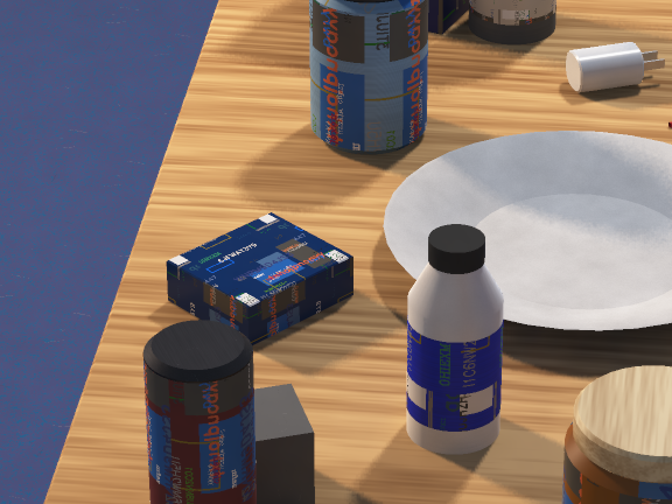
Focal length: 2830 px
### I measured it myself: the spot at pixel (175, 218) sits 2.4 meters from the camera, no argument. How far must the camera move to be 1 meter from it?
1.4 meters

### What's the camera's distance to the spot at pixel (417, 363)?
~2.07 meters

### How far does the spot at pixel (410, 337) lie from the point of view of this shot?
~2.07 meters

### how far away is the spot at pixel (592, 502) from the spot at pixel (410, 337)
~0.32 meters

